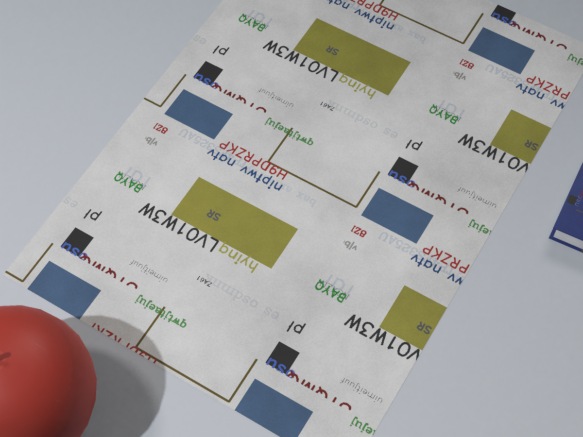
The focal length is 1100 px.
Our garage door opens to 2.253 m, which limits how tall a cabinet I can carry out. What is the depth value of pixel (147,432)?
0.543 m
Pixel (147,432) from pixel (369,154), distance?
0.197 m
